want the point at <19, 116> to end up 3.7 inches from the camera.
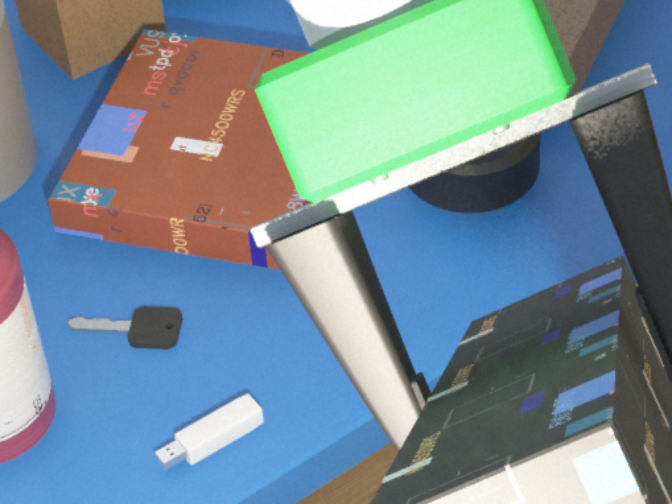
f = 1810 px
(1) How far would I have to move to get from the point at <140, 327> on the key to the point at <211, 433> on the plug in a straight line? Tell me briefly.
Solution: ~3.3 inches
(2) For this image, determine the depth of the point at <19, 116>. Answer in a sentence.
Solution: It's roughly 37.6 inches from the lens.
